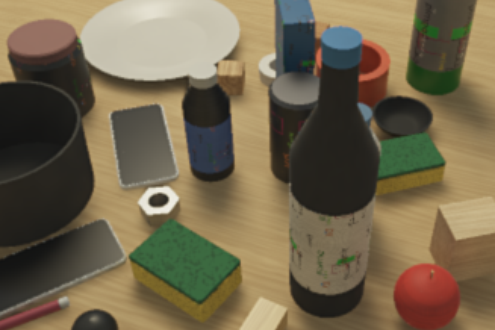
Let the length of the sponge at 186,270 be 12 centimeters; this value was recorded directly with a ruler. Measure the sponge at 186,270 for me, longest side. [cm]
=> 12 centimeters.
